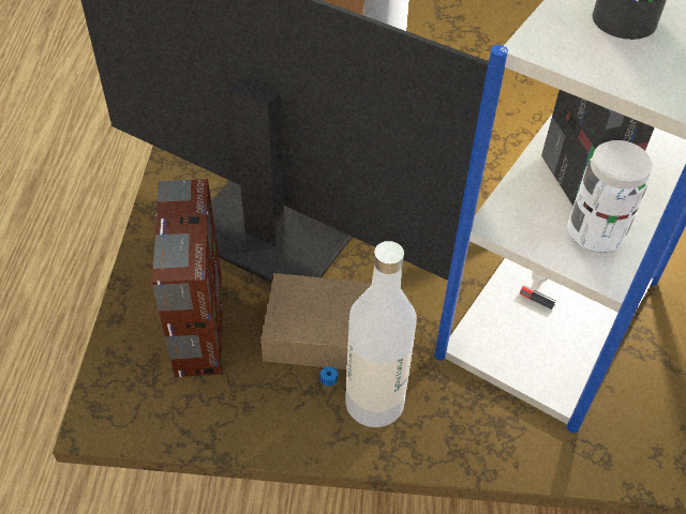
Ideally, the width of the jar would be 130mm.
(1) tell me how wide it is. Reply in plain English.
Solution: The jar measures 62mm across.
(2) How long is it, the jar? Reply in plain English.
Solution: Along its longest axis, the jar measures 123mm.
